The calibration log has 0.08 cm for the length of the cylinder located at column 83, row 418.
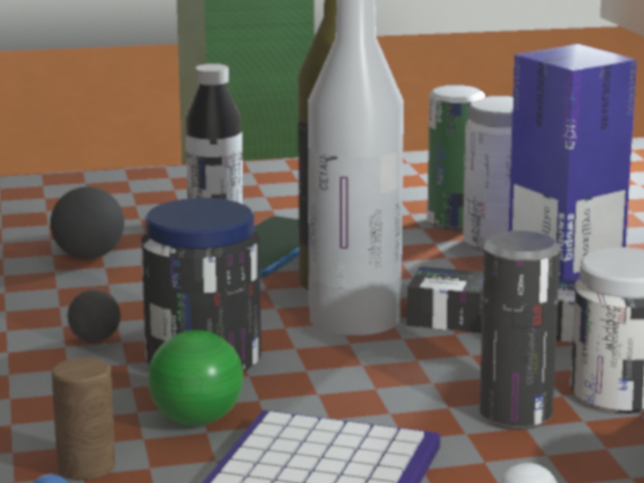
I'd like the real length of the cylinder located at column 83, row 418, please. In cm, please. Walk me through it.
0.08 cm can't be right, so I'll go by the picture.
Distance from the camera ≈ 102.8 cm
Edges: (80, 357), (87, 479)
Size in pixels = √((87 − 80)² + (479 − 357)²) = 122 px
Focal length ≈ 1560 px
Physical size = distance from the camera × size in pixels / focal length = 102.8 × 122 / 1560 = 8.0 cm
